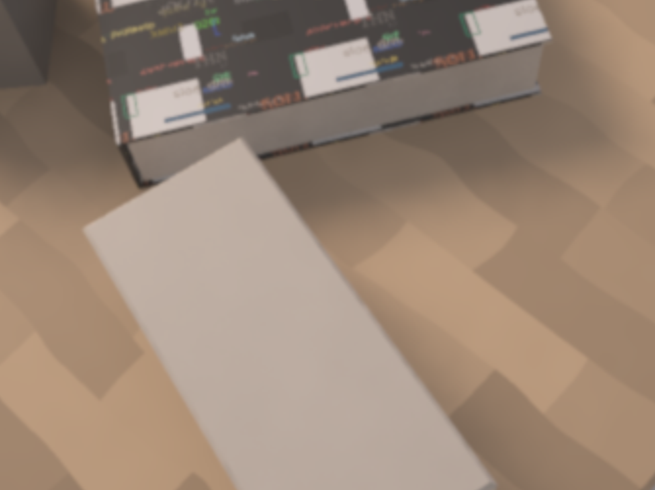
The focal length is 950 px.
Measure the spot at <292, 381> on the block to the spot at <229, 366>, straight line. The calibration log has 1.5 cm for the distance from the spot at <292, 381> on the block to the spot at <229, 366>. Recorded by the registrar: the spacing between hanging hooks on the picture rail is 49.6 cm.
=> 1.5 cm
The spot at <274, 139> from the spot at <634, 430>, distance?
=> 12.9 cm
